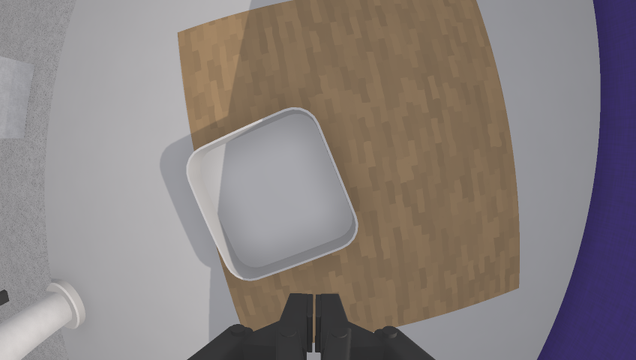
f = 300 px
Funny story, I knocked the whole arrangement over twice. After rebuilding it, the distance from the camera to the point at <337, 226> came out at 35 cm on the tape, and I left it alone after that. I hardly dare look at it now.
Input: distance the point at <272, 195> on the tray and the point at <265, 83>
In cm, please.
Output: 13.1
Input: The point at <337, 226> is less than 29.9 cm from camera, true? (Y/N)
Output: N
